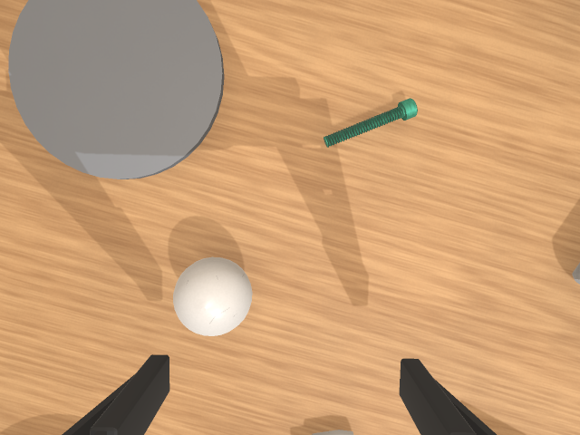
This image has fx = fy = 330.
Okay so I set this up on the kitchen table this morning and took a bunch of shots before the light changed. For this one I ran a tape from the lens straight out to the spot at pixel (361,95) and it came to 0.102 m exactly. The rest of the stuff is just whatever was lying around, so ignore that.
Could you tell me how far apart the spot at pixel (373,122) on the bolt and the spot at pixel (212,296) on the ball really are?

approximately 0.068 m

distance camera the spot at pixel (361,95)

0.102 m

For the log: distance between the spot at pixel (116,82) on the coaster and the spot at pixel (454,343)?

approximately 0.136 m

